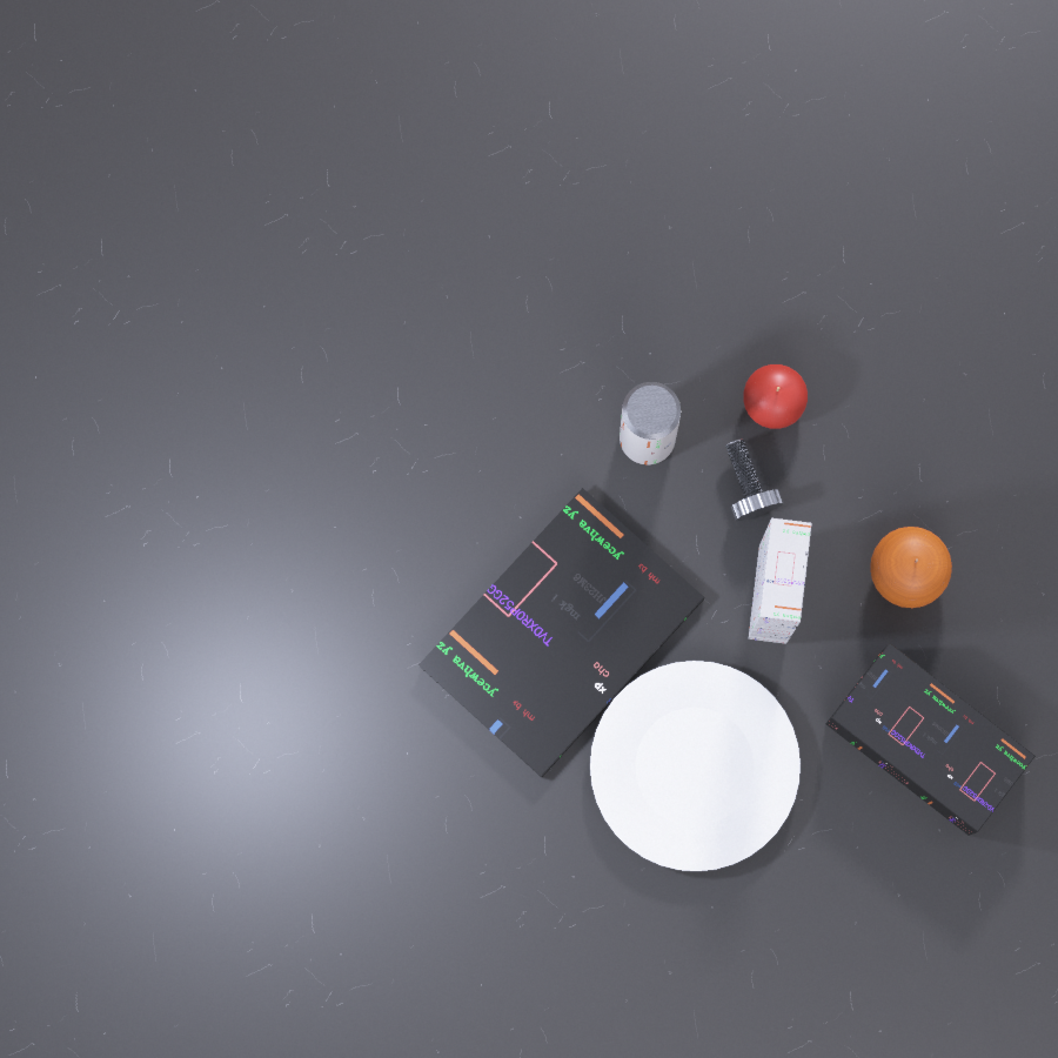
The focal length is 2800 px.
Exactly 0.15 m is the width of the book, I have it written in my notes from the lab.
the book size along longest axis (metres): 0.22
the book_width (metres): 0.15
